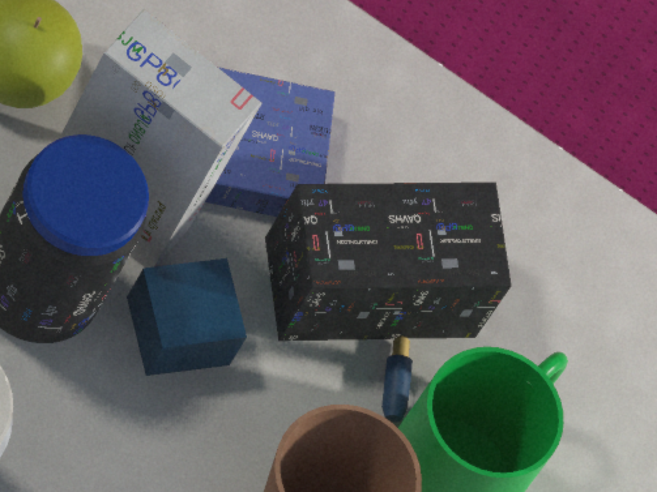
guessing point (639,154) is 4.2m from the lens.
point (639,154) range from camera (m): 4.3
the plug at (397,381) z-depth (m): 3.9
